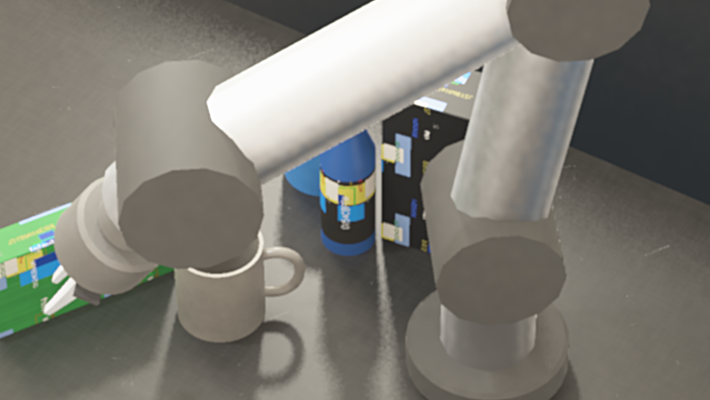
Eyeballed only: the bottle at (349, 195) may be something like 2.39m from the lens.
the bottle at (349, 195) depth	2.54m
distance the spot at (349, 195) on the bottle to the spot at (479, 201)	0.25m
